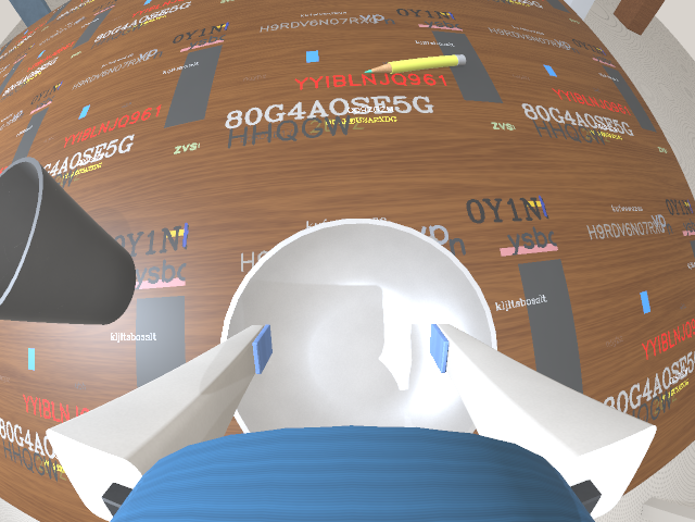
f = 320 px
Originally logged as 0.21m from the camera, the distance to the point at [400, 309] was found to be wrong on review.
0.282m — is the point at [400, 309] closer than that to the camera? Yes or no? yes
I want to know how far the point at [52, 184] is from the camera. approx. 0.109m
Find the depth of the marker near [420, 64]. approx. 0.246m
